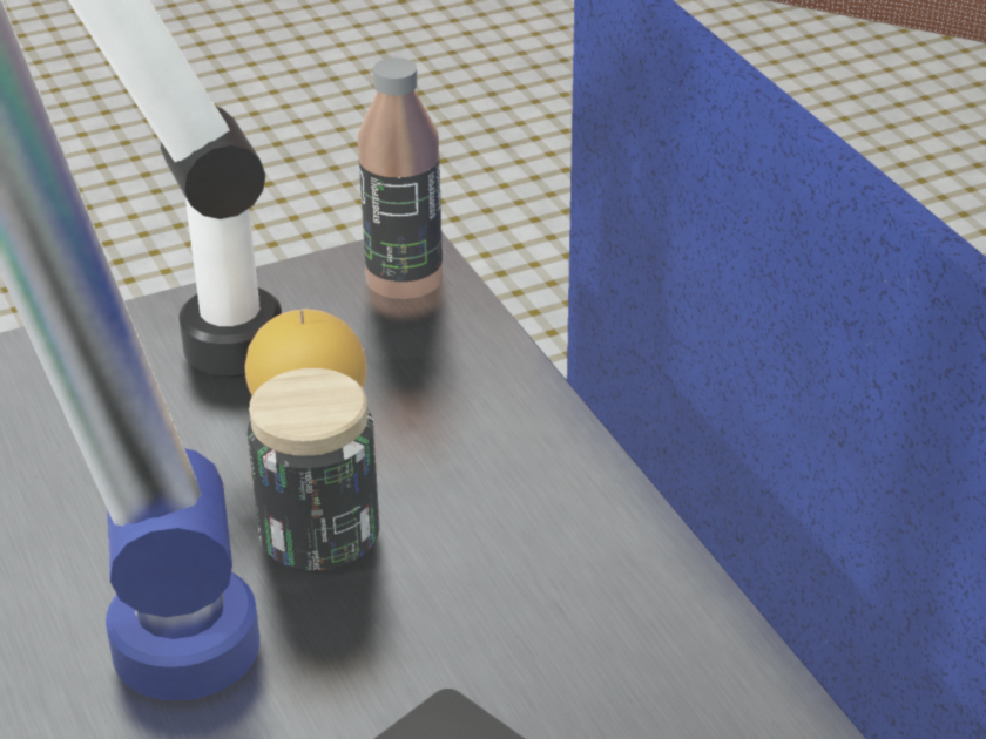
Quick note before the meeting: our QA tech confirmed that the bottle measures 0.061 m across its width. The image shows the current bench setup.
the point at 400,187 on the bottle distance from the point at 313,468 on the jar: 0.329 m
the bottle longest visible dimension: 0.197 m
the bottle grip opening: 0.061 m
